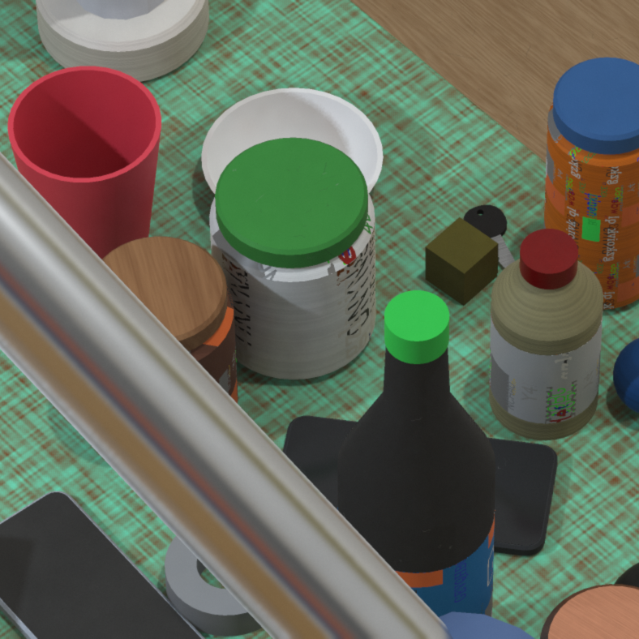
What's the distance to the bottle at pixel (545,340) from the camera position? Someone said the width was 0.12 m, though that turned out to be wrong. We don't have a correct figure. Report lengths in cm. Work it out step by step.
Physical size ≈ 5.7 cm
Opposite edges: (490, 332), (601, 336)
Size in the image = √((601 - 490)² + (336 - 332)²) = 111 px
Focal length ≈ 4670 px
Distance = focal length × physical size / size in the image = 4670 × 5.7 / 111 = 239.8 cm
